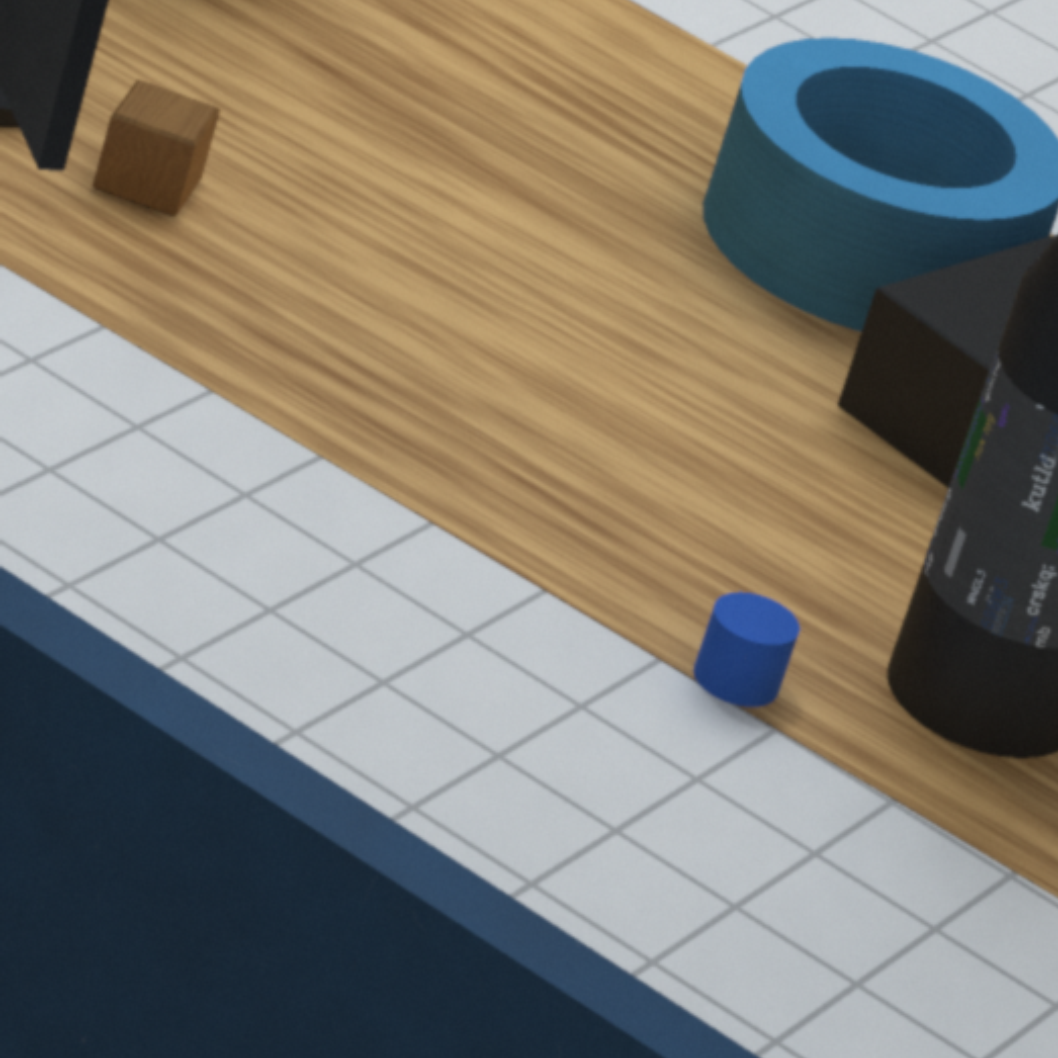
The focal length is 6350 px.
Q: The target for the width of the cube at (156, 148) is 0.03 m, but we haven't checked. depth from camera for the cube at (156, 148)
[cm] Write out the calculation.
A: True span ≈ 3.3 cm
Edges: (107, 130), (205, 165)
Span in pixels = √((205 - 107)² + (165 - 130)²) = 104 px
Depth = focal length · true span / span in pixels = 6350 · 3.3 / 104 = 201.5 cm
